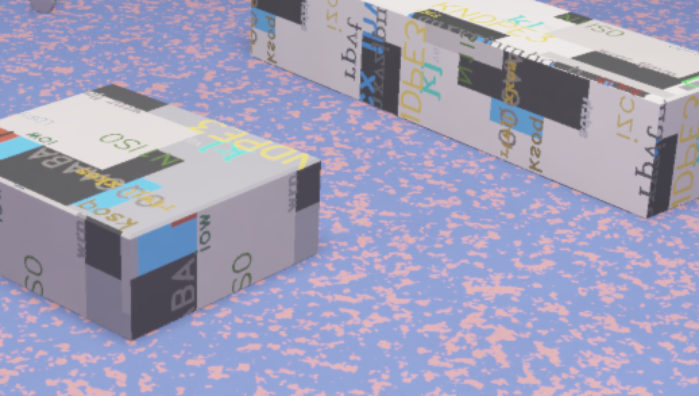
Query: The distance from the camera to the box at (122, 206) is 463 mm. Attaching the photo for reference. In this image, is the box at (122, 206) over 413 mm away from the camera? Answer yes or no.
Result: yes
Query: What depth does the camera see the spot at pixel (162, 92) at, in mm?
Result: 648 mm
